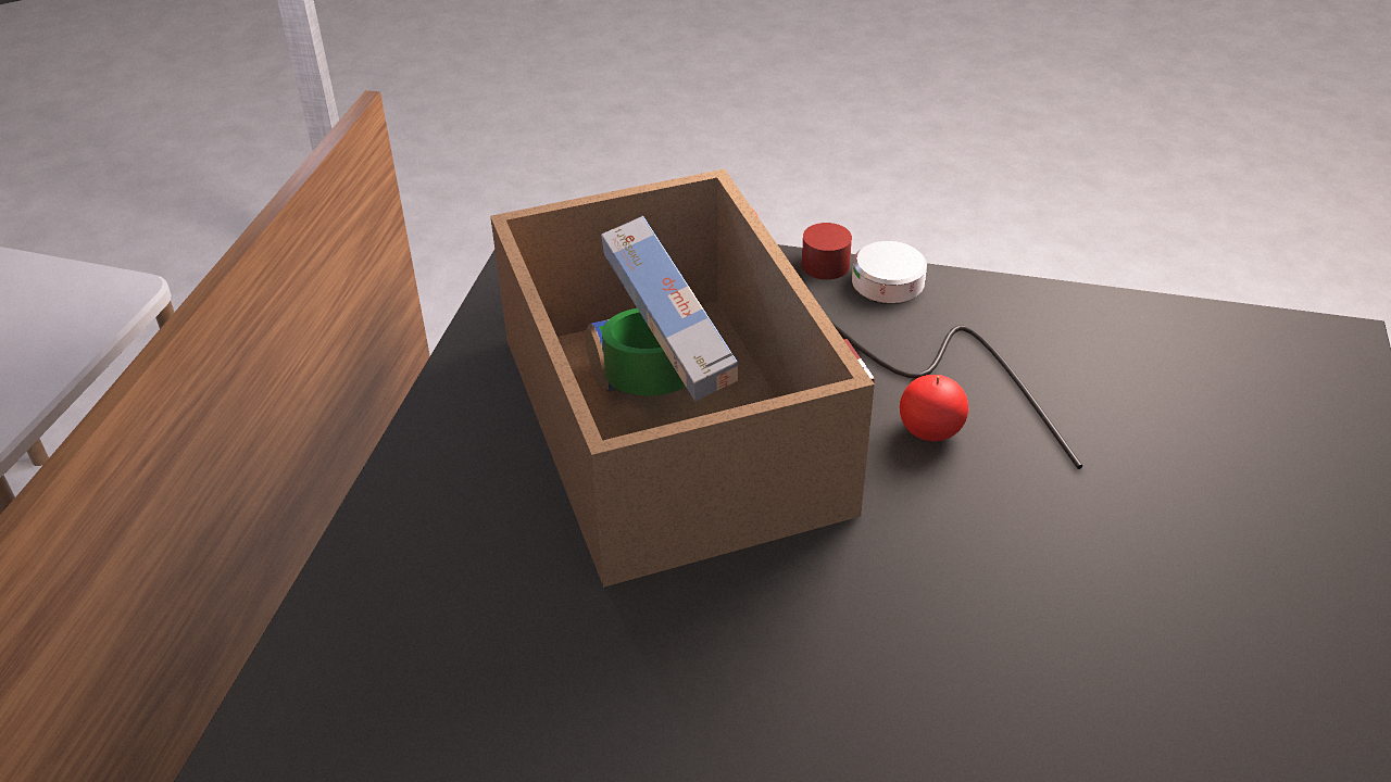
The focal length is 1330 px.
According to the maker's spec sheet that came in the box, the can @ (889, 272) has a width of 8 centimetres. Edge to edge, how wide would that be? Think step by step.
Actual span = 8.0 cm, as given
There's nothing to calculate: the width is 8.0 cm.
